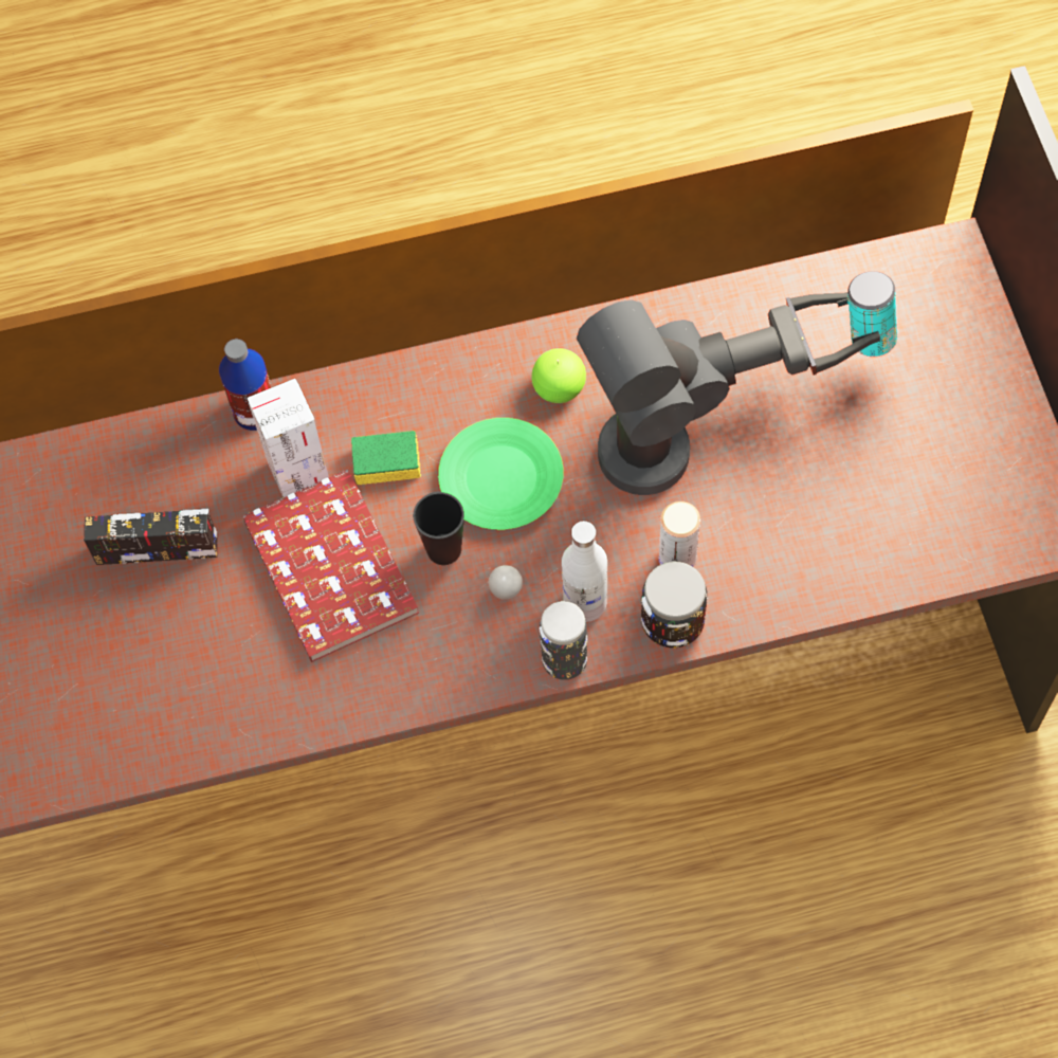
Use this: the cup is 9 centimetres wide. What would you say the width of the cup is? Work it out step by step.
True size ≈ 9.0 cm (your figure)
No estimate is needed, so the answer is 9.0 cm.
